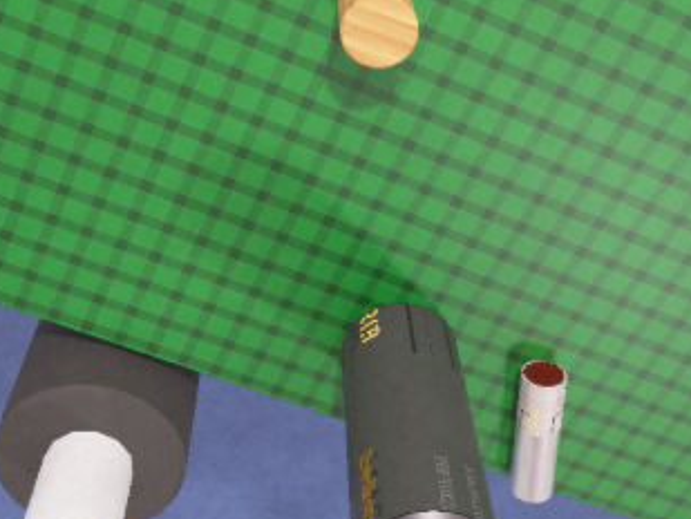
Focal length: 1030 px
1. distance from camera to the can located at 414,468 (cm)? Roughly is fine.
37 cm
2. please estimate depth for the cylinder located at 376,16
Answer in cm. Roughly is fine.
36 cm
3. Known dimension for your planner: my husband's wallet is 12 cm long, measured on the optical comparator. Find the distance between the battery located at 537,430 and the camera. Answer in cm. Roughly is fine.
48 cm
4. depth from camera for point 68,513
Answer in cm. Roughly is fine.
43 cm
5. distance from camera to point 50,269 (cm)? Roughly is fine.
45 cm
